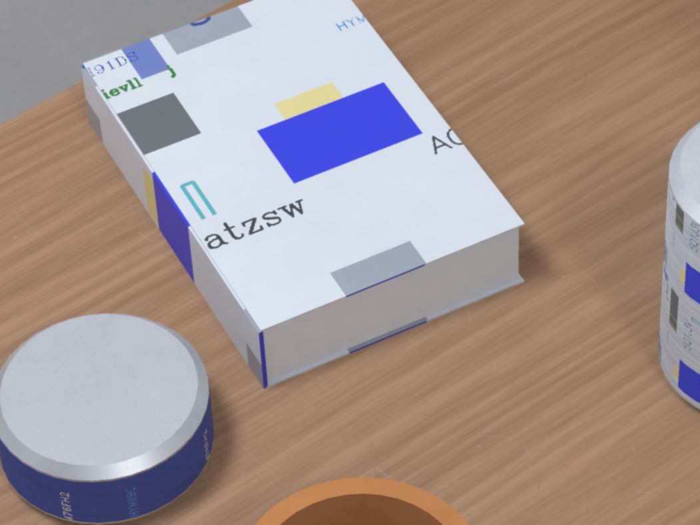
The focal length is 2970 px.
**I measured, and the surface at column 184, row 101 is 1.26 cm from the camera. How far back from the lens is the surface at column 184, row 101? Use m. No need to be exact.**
That 1.26 cm doesn't fit this picture. I'd estimate 1.26 metres.

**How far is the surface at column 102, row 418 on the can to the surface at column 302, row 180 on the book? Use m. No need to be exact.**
0.15 metres

